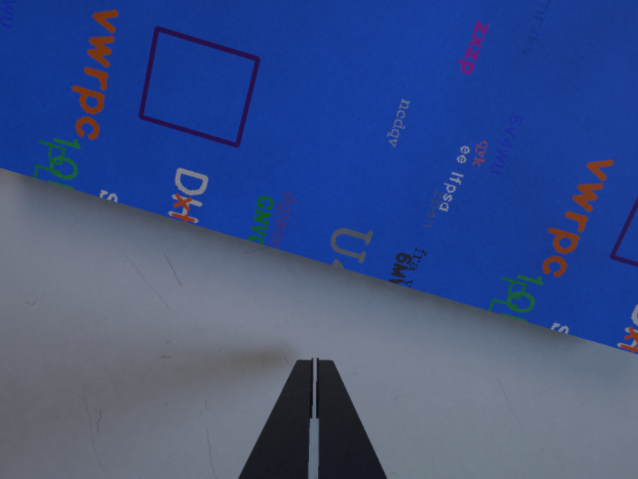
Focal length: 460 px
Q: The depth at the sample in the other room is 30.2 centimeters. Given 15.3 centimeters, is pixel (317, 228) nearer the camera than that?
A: Yes.
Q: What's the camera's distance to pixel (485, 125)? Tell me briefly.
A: 10.6 centimeters from the camera.
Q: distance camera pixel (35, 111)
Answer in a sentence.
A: The camera is 11 centimeters from pixel (35, 111).
